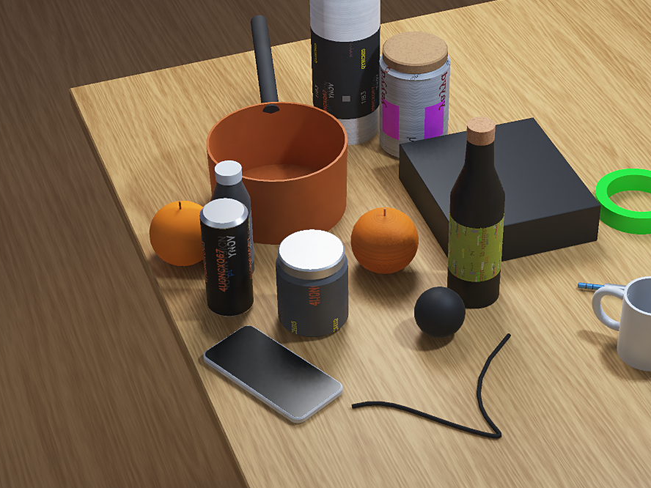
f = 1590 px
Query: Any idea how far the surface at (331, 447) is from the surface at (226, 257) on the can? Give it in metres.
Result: 0.25 meters
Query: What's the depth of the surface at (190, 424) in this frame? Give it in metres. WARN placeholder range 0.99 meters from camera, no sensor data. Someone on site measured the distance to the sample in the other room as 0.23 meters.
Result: 2.93 meters
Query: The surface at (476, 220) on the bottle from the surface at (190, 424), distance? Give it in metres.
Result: 1.33 meters
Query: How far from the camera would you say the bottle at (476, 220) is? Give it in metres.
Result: 1.72 meters
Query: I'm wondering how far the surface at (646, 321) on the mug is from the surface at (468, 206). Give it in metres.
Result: 0.23 meters
